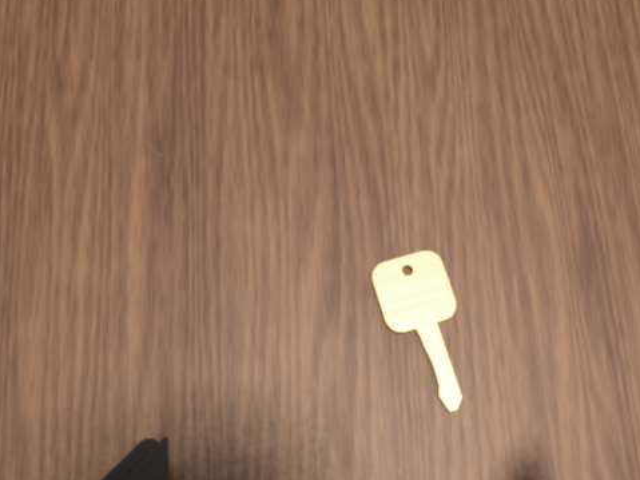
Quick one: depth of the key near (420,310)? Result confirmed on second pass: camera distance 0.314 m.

The camera is 0.314 m from the key near (420,310).

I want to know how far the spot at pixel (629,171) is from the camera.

Depth: 0.338 m.

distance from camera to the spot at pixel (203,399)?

The camera is 0.308 m from the spot at pixel (203,399).

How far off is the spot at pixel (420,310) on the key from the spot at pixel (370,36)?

0.126 m

